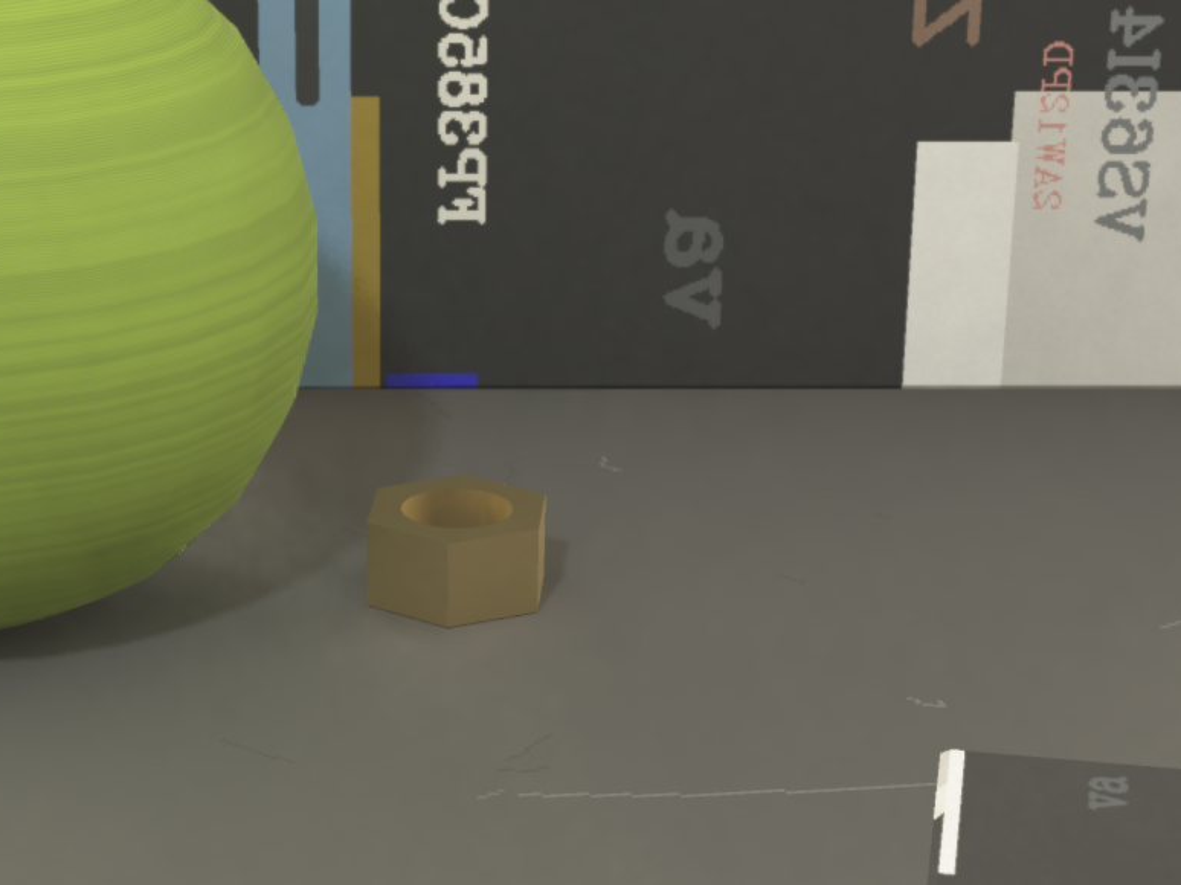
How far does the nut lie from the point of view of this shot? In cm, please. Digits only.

34.1

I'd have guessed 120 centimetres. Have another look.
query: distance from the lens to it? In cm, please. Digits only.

34.1

